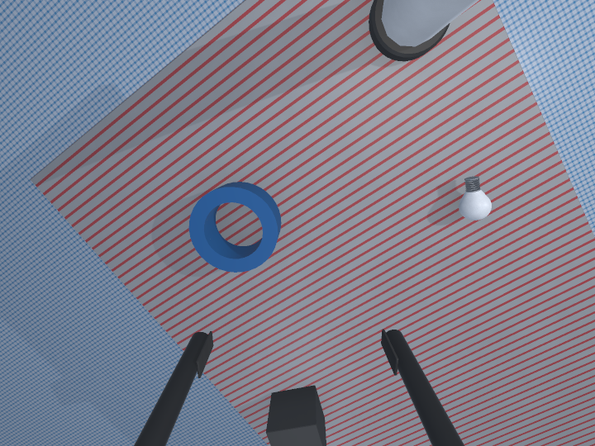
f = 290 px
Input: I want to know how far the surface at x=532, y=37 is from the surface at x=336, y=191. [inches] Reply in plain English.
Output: The distance from the surface at x=532, y=37 to the surface at x=336, y=191 is 40 inches.
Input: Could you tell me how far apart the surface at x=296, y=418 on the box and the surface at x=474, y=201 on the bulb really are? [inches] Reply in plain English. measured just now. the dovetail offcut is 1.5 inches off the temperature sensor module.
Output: The segment joining the surface at x=296, y=418 on the box and the surface at x=474, y=201 on the bulb has a length of 16 inches.
